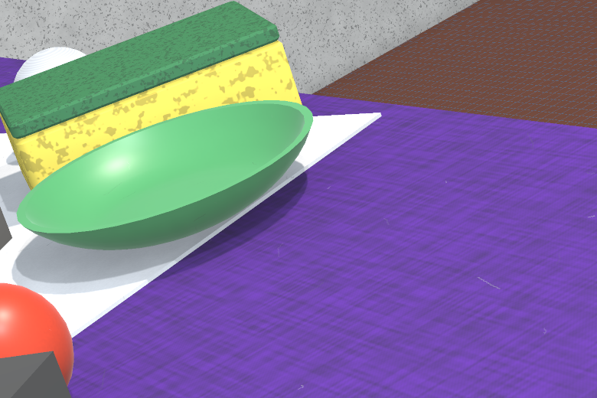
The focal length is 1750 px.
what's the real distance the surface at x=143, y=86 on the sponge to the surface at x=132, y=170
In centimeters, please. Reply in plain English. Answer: The distance is about 3.2cm.
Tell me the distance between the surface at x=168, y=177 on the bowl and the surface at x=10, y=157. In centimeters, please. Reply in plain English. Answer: Approximately 13.5cm.
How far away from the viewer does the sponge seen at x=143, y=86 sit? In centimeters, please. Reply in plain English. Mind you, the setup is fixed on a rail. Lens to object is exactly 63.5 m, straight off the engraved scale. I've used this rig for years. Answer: Roughly 63.5cm. The 63.5 m figure must have the wrong number or unit.
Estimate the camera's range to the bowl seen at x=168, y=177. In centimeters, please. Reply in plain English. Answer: Somewhere near 62.1cm.
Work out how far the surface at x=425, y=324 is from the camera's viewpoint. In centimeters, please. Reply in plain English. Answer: About 45.3cm from the camera.
